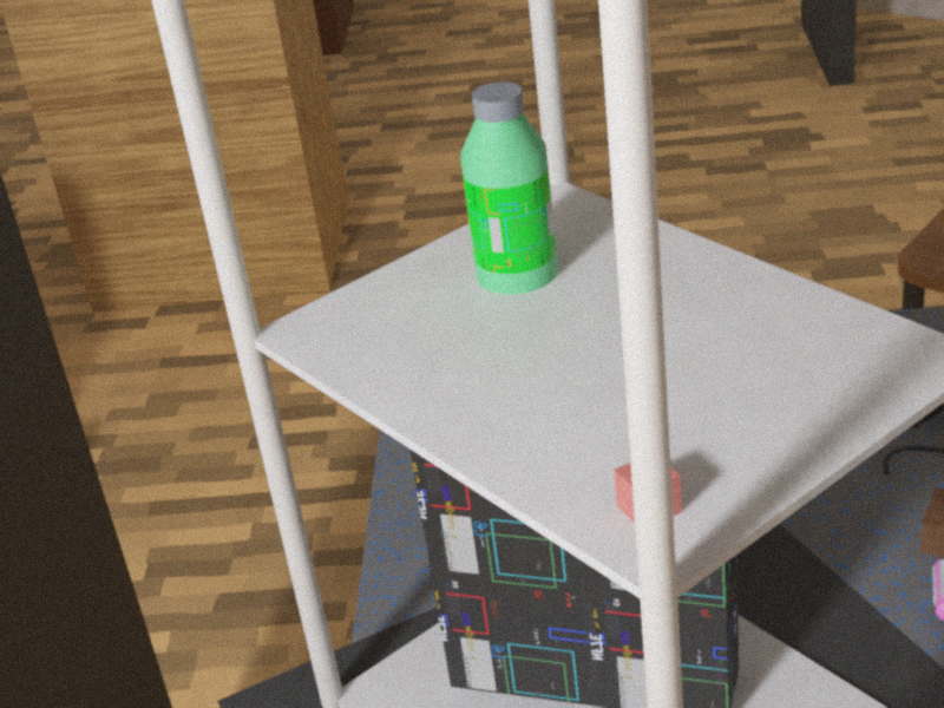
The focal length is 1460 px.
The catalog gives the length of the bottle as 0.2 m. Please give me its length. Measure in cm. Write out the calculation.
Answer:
Actual size ≈ 20.0 cm (given)
So the length is 20.0 cm.
